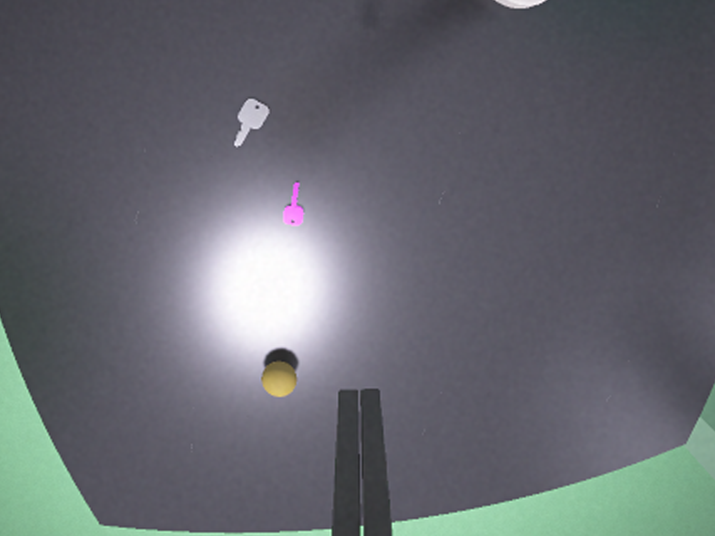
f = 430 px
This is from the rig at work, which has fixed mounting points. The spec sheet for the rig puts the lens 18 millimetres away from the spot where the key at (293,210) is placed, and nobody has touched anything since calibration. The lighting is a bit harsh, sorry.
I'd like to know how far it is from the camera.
I think there's been a mix-up: it looks like 417 millimetres, not 18 millimetres.
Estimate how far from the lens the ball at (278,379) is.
446 millimetres.
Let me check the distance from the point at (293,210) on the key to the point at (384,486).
344 millimetres.
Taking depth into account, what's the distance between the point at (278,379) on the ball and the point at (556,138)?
400 millimetres.
